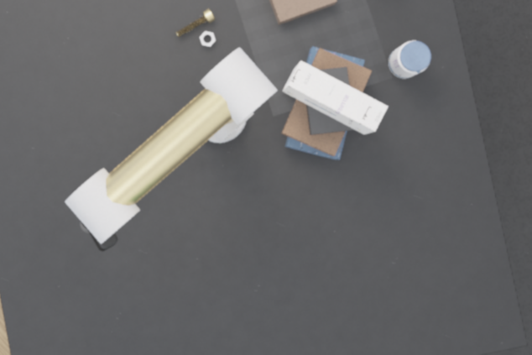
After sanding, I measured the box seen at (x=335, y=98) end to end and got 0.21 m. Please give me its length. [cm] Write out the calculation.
Actual span ≈ 21.0 cm (from the question)
No estimate is needed, so the answer is 21.0 cm.
